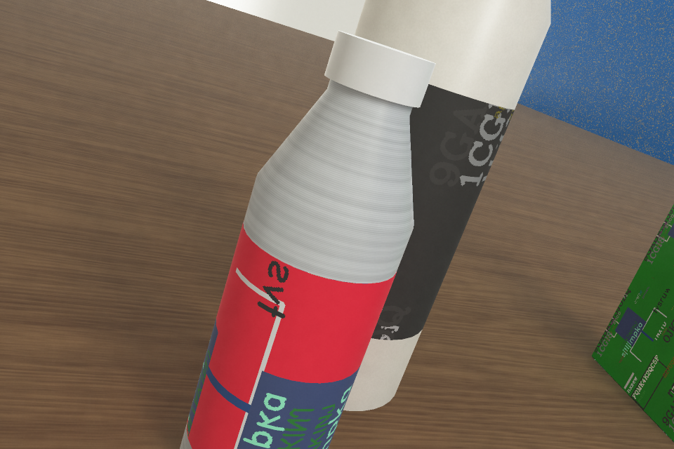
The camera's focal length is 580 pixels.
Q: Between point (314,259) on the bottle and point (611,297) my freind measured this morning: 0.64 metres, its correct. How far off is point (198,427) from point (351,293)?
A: About 0.098 metres.
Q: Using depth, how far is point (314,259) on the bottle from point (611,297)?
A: 0.64 metres.
